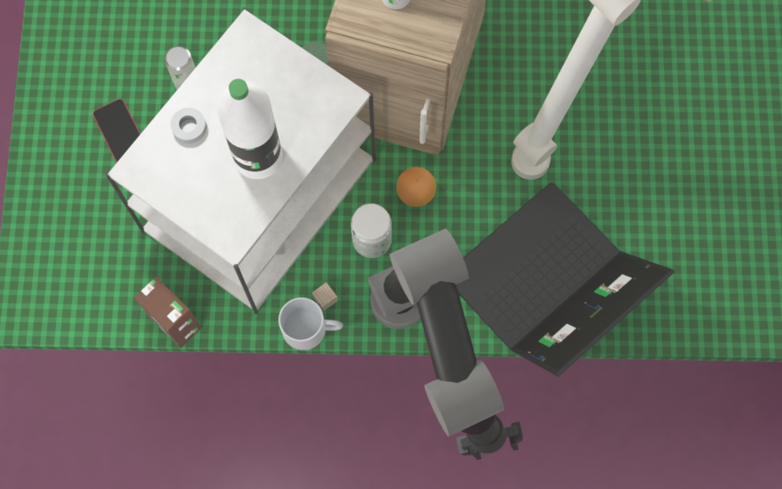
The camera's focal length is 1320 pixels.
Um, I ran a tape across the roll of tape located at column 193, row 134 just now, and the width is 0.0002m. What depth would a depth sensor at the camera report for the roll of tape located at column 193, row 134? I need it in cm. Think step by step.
0.0002m can't be right, so I'll go by the picture.
Real size ≈ 6.1 cm
Endpoints: (173, 133), (203, 118)
Apparent size = sqrt((203 - 173)^2 + (133 - 118)^2) = 34 px
Depth = focal length * real size / apparent size = 1320 * 6.1 / 34 = 236.8 cm
